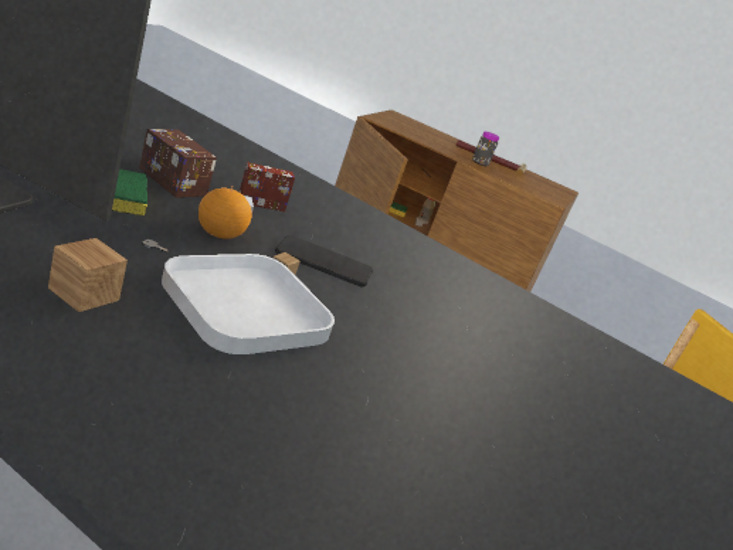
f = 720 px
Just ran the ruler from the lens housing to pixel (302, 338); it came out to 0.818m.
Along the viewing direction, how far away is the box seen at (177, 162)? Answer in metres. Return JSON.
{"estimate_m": 1.055}
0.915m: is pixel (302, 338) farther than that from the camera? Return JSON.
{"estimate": false}
